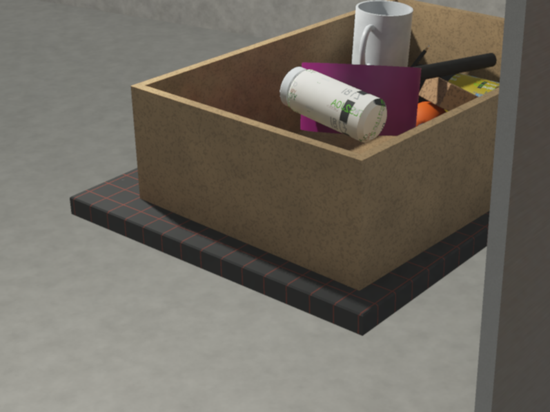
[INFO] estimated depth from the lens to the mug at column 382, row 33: 164.2 cm
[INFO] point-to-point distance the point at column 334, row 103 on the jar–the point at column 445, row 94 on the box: 26.5 cm
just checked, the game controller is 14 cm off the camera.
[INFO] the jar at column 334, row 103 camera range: 137.4 cm
